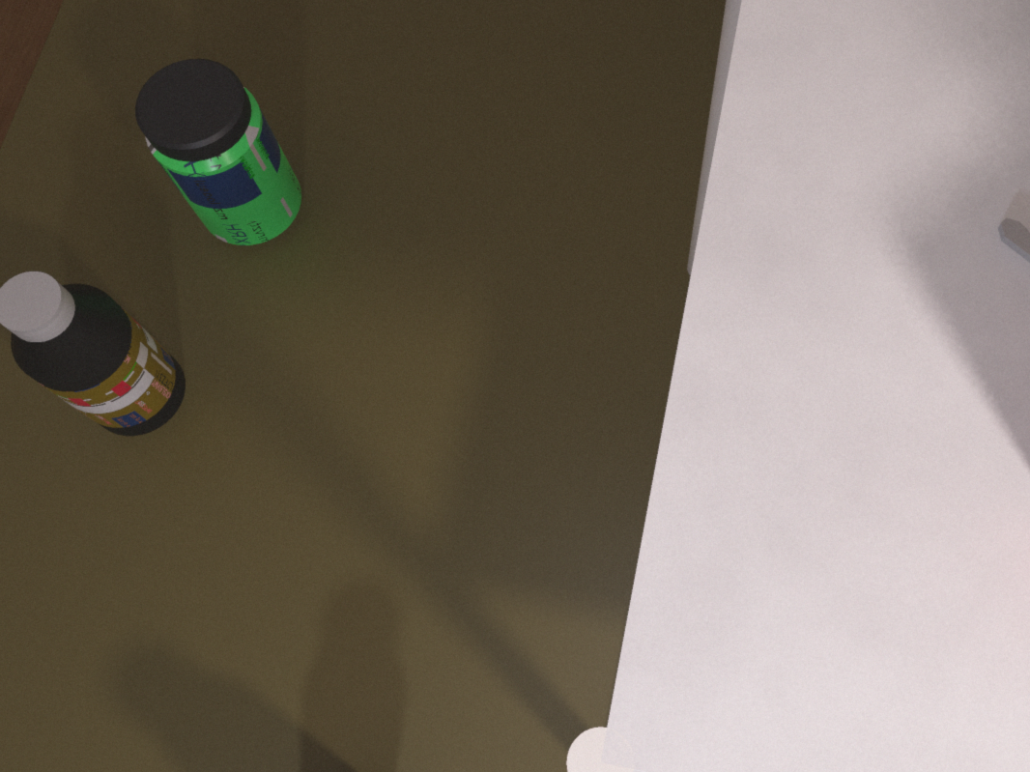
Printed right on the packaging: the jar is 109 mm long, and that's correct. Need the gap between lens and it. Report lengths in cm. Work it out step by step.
Actual span ~ 10.9 cm (from the question)
Edges: (161, 68), (281, 232)
Span in pixels = sqrt((281 - 161)**2 + (232 - 68)**2) = 203 px
Focal length ~ 1050 px
Distance from the camera = focal length * actual span / span in pixels = 1050 * 10.9 / 203 = 56.4 cm
